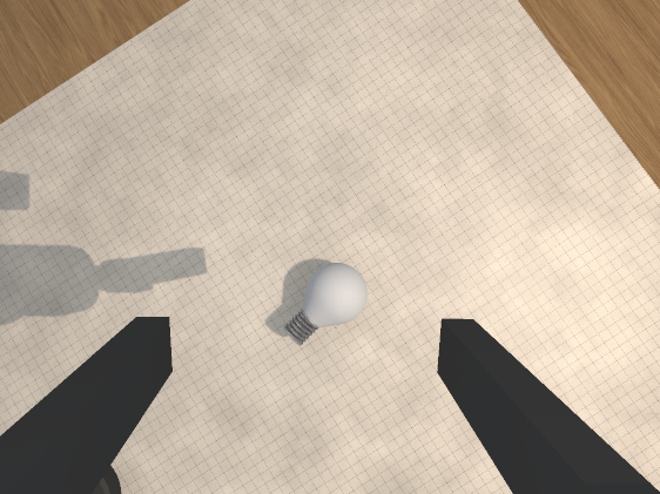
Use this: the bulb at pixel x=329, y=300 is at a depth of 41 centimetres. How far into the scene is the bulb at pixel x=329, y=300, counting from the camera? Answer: 41 centimetres.
